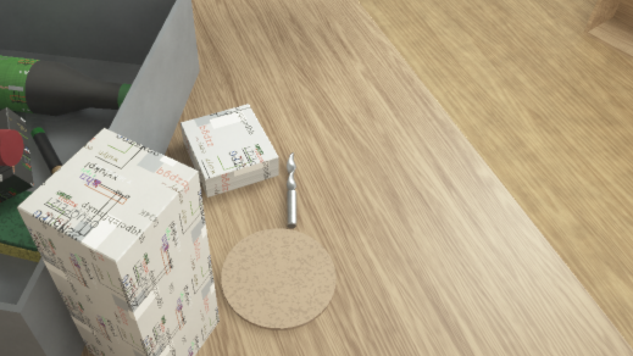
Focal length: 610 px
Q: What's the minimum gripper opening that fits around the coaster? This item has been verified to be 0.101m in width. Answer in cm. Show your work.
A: Real size = 10.1 cm (from the question)
There's nothing to calculate: the width is 10.1 cm.
